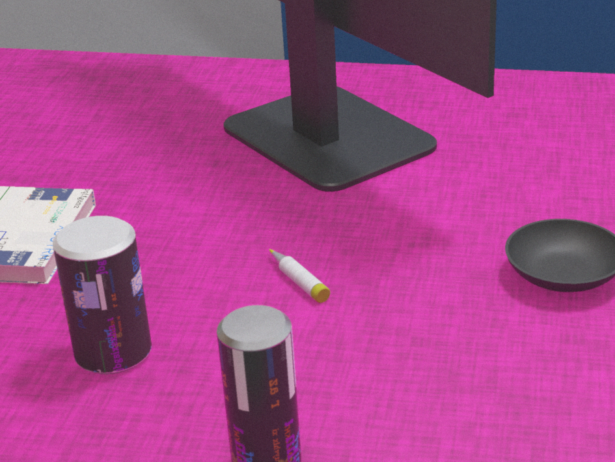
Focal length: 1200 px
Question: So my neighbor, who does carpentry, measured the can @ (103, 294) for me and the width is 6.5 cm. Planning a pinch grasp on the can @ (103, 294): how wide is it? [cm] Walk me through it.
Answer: Actual size = 6.5 cm, as given
Answer: 6.5 cm
